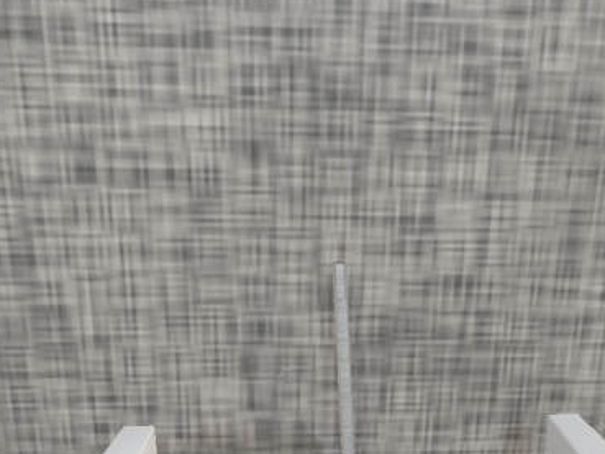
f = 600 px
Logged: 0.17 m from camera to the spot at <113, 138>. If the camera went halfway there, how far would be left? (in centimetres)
8.5 cm.
